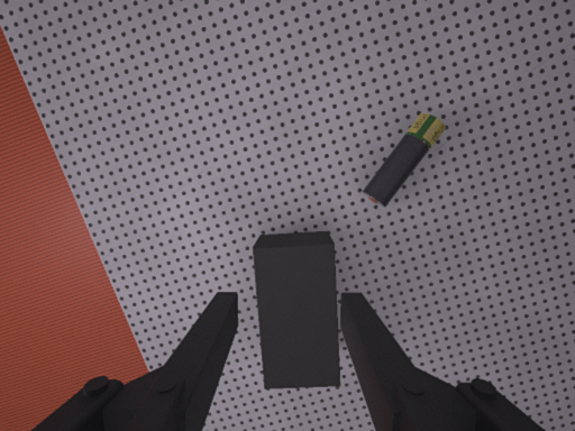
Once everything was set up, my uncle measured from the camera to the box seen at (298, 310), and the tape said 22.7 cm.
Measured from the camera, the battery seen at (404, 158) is 23.4 cm away.
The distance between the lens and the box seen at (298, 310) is 22.7 cm.
